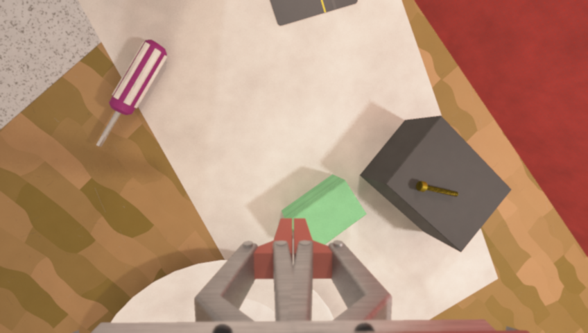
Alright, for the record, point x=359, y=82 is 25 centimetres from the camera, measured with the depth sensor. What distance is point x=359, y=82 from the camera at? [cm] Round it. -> 25 centimetres
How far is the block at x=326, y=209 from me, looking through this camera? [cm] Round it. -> 22 centimetres
